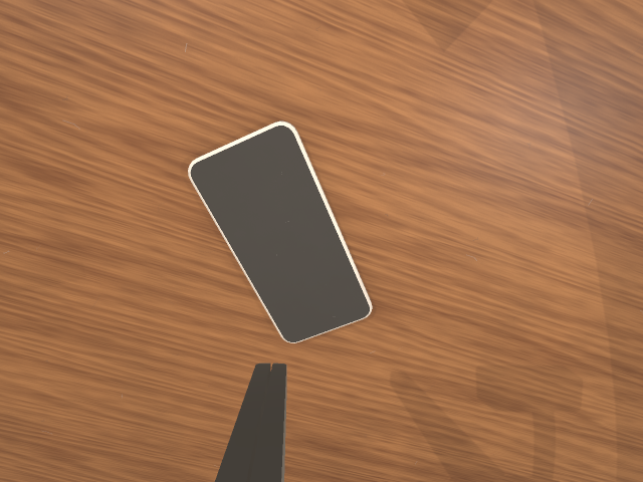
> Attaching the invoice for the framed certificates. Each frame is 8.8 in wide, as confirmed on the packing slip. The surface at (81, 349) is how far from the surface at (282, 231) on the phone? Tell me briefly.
My estimate is 7.5 in.
